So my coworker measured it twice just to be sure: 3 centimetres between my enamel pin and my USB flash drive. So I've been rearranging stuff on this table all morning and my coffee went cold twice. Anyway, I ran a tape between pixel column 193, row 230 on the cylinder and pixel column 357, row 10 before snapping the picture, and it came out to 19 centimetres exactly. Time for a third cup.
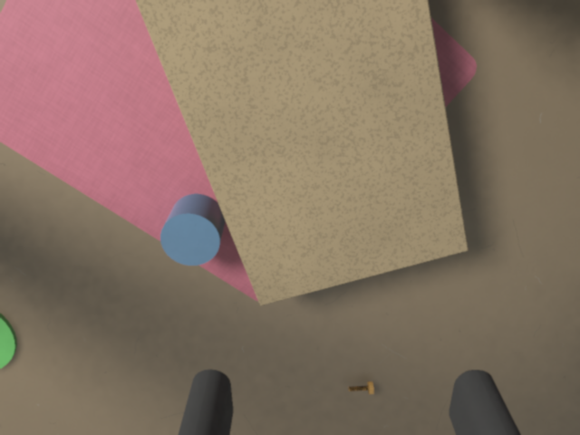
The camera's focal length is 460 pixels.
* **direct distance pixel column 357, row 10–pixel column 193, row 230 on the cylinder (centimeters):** 19
